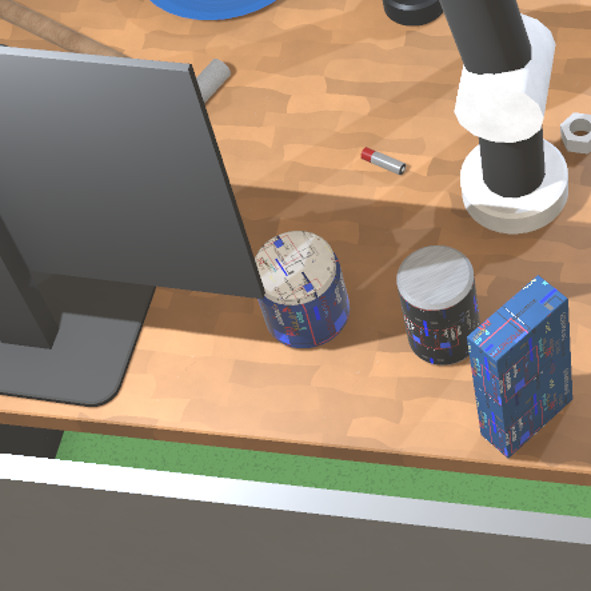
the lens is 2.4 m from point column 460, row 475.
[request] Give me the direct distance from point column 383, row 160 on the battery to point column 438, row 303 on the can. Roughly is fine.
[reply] 0.3 m
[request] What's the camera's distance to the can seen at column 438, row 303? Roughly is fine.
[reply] 1.5 m
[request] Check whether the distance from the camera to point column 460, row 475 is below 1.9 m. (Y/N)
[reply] N
